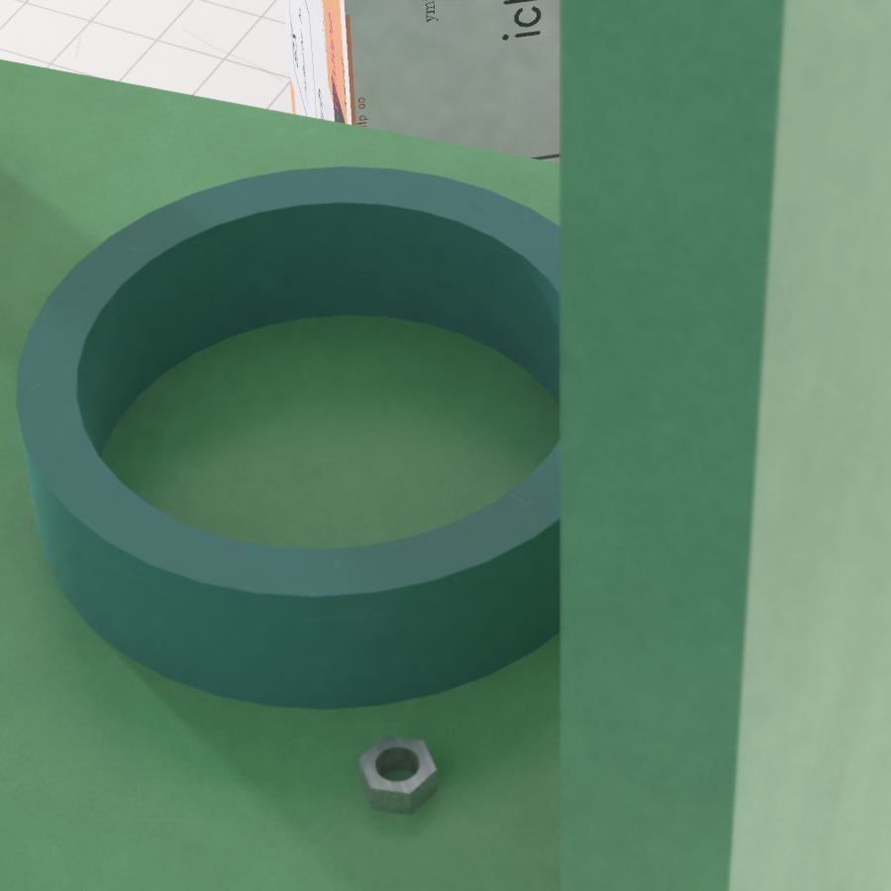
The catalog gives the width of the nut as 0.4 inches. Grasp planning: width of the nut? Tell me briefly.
The width of the nut is 0.4 inches.

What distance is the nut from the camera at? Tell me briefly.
The nut sits 15.9 inches from the camera.

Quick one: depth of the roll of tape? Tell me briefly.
The camera sees the roll of tape at a depth of 15.6 inches.

